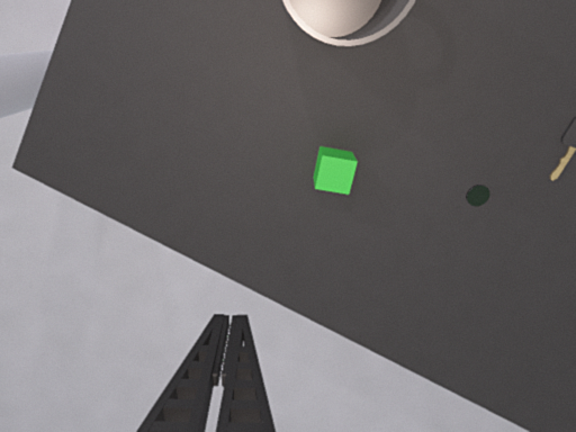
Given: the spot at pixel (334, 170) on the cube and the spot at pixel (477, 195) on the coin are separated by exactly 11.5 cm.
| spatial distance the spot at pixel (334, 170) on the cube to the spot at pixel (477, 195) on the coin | 11.5 cm. |
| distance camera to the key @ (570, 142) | 28.7 cm. |
